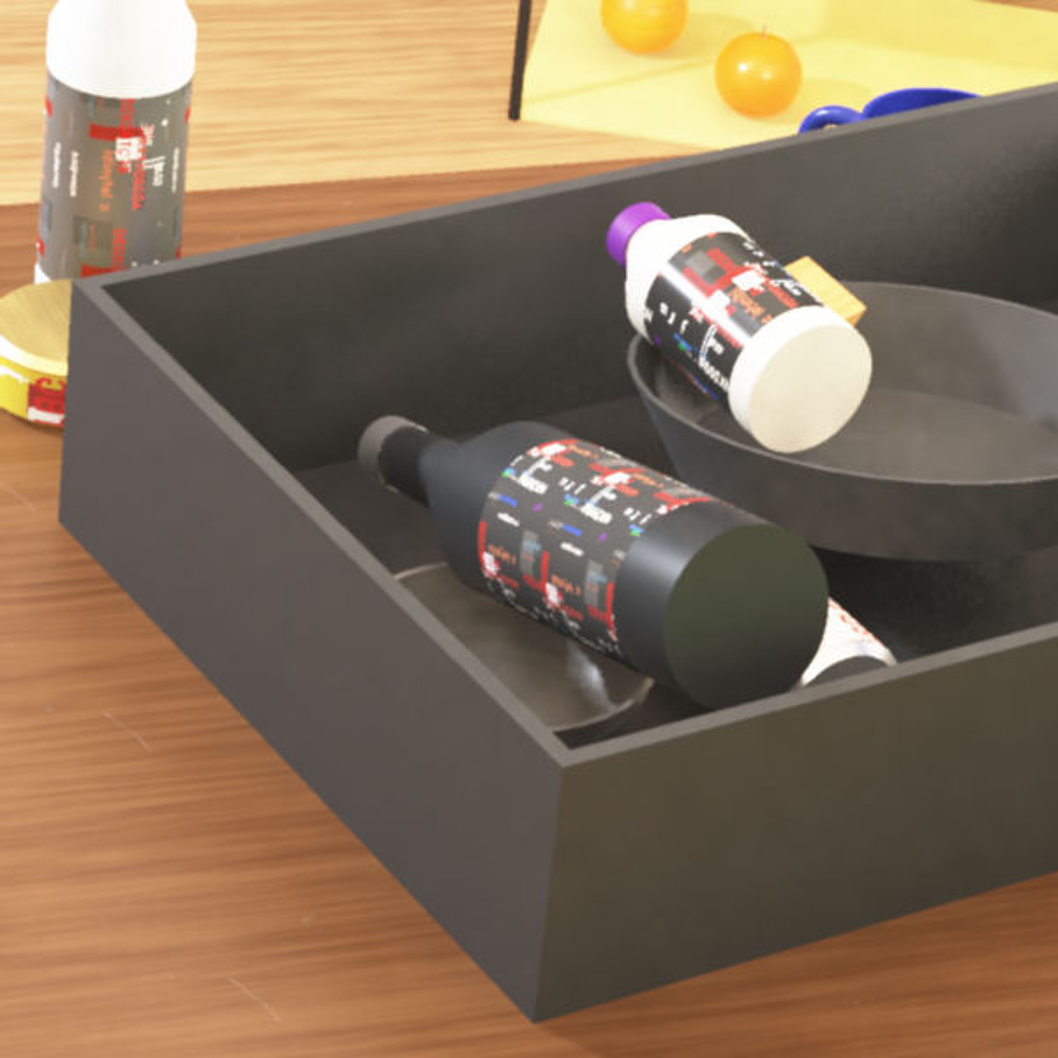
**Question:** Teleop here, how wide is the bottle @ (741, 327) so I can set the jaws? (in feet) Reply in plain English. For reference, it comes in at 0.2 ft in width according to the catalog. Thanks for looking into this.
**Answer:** 0.2 ft

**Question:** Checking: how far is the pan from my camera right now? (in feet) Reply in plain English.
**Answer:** 8 ft.

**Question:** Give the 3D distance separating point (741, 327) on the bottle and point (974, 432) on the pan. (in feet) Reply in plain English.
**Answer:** It comes to 0.5 ft.

